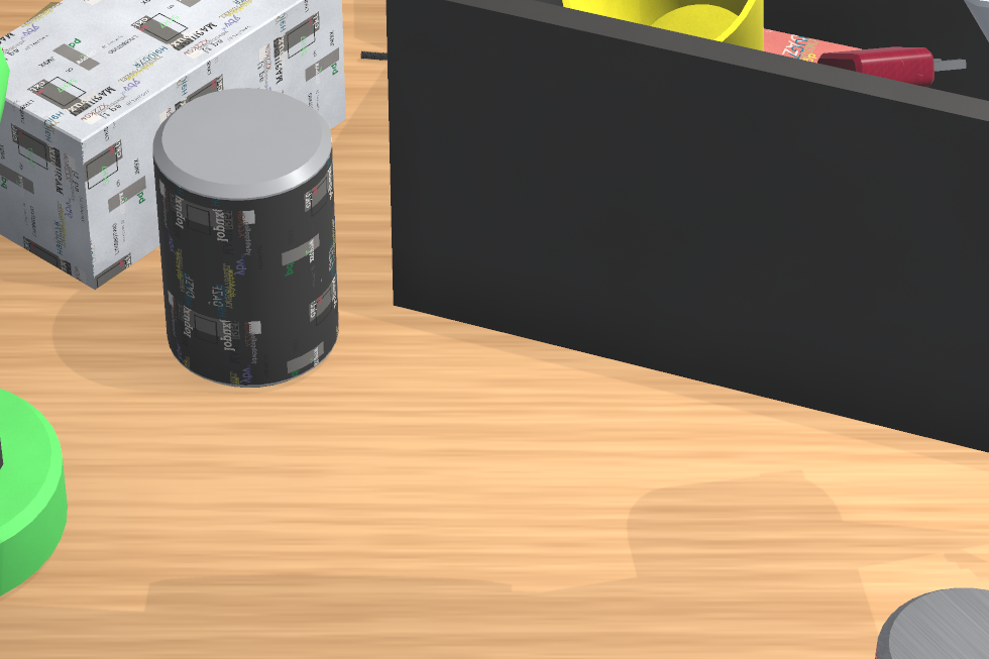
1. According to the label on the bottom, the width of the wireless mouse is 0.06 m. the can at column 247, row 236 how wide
Roughly 0.07 m.
